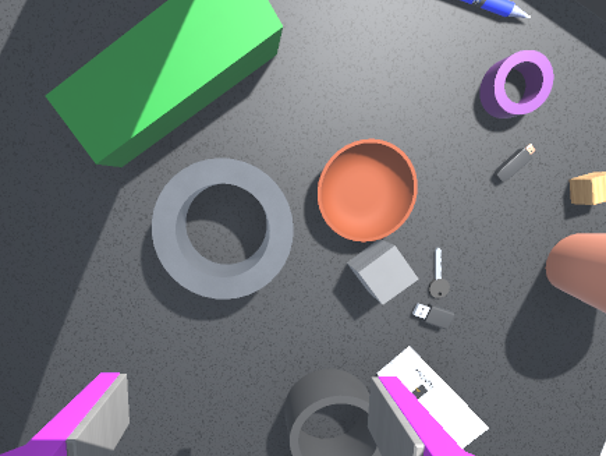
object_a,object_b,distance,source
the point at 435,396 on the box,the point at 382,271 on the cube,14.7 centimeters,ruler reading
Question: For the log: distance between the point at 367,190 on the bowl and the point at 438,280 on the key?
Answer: 14.6 centimeters

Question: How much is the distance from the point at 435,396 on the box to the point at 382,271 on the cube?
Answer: 14.7 centimeters

